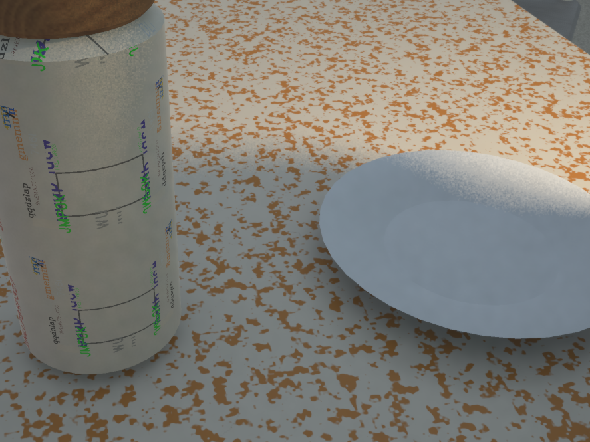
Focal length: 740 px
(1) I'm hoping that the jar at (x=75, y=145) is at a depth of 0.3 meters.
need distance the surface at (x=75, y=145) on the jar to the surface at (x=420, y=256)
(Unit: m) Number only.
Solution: 0.185
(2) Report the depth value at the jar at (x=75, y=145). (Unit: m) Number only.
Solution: 0.221
